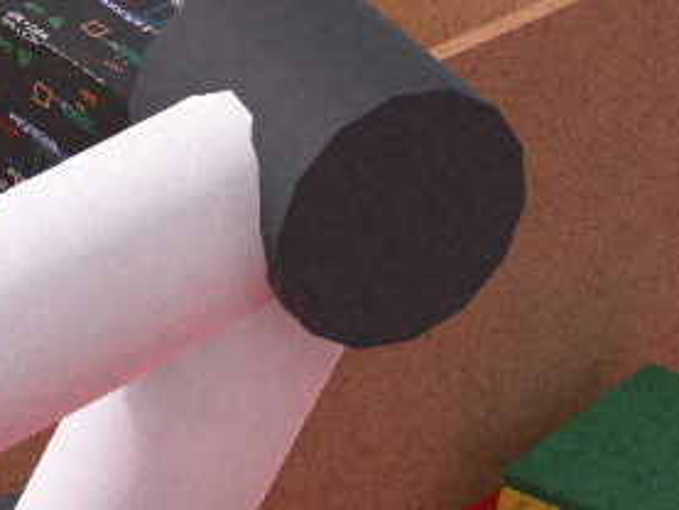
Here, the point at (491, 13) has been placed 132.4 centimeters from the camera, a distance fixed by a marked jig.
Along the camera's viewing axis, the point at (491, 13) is 132.4 centimeters out.
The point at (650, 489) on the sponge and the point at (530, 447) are 5.7 centimeters apart.
